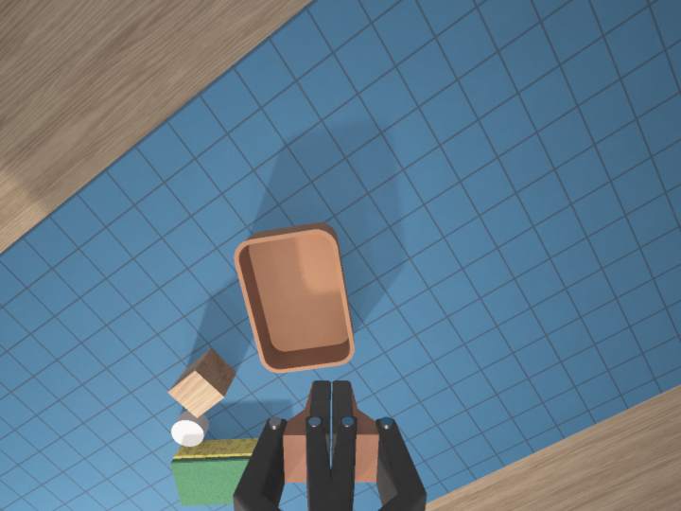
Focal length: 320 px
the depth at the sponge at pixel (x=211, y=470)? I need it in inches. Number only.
14
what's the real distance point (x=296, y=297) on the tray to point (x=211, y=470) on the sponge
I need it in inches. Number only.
8.6
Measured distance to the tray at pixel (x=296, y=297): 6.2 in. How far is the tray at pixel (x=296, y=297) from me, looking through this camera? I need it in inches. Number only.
6.2
